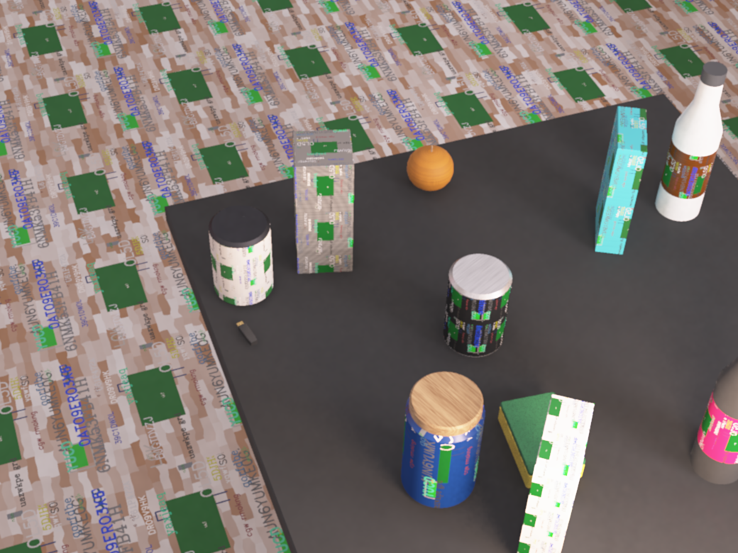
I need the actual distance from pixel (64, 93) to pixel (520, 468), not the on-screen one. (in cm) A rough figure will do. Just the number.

181

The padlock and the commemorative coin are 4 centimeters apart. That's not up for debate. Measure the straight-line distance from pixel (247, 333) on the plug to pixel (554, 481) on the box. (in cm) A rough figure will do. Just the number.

47

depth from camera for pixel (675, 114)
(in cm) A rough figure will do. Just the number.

181

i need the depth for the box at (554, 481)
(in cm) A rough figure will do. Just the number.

116

